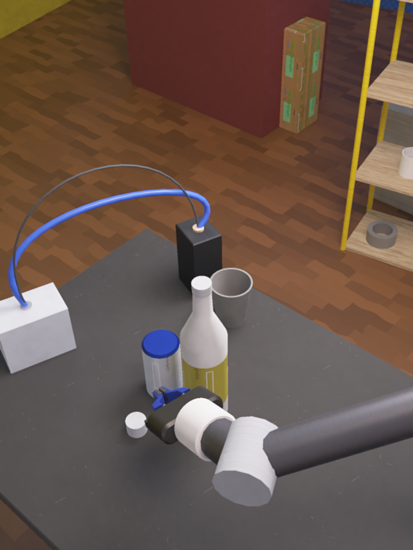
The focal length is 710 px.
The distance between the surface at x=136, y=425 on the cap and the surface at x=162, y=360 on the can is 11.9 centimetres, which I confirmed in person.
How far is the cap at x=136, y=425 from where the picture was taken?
Approximately 120.5 centimetres
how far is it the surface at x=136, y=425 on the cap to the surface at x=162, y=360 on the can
11.9 centimetres
